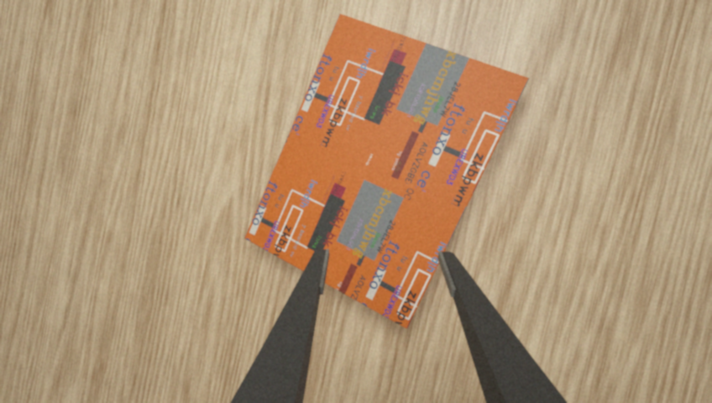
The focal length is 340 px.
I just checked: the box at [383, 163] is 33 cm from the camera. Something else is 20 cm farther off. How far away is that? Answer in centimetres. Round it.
That comes to 53 cm.
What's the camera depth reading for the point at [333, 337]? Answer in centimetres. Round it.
The depth is 37 cm.
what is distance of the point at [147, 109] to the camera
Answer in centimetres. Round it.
44 cm.
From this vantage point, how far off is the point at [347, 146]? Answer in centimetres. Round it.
The depth is 34 cm.
